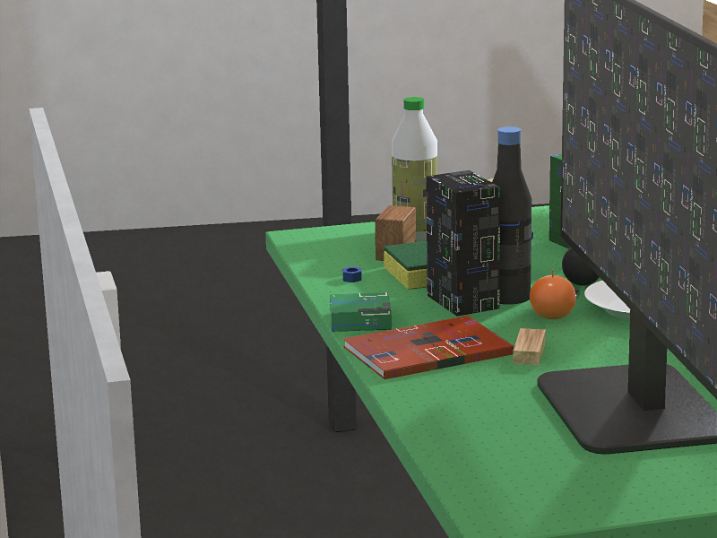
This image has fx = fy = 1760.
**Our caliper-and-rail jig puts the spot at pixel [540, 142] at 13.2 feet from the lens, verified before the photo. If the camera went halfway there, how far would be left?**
6.6 feet

